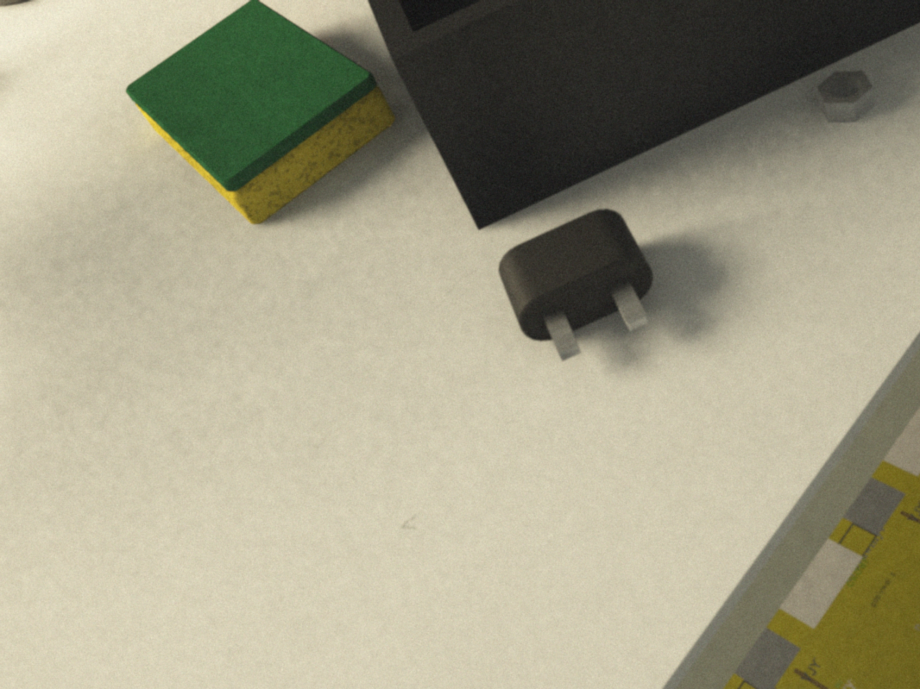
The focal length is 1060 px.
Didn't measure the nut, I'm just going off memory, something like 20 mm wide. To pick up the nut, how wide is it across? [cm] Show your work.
Distance ≈ 35.0 cm
Opposite edges: (818, 99), (872, 94)
Size in pixels = √((872 - 818)² + (99 - 94)²) = 54 px
Actual size = distance · size in pixels / focal length = 35.0 · 54 / 1060 = 1.8 cm
